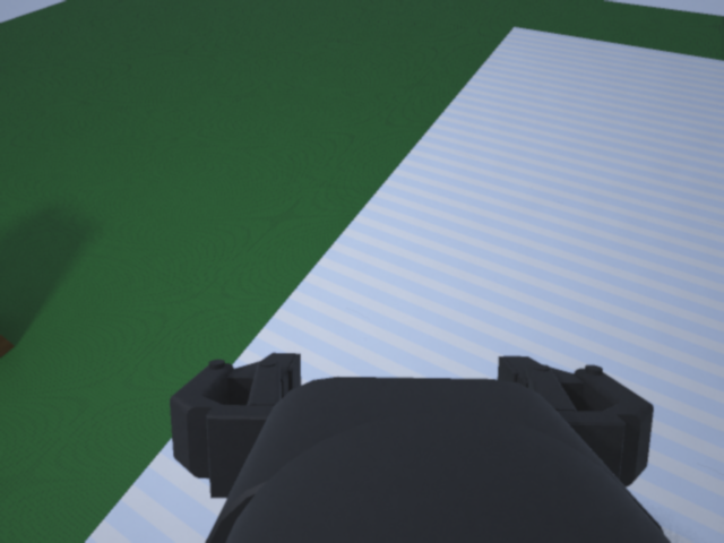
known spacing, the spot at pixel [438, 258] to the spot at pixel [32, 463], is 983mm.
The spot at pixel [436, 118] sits 1724mm from the camera.
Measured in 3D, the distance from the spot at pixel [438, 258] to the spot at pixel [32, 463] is 983mm.
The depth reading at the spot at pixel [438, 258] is 347mm.
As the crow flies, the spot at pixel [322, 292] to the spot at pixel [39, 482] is 891mm.
